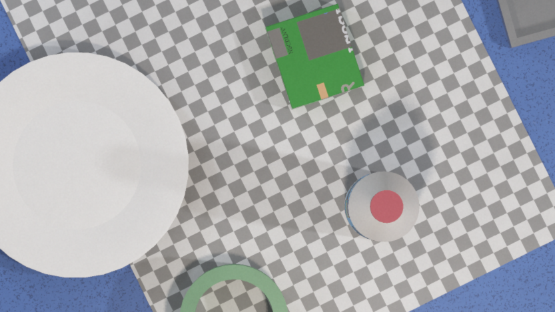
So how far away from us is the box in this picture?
2.73 m from the camera.
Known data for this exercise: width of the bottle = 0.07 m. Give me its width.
0.07 m wide.
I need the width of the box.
0.07 m
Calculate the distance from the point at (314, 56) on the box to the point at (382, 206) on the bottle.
It comes to 0.22 m.
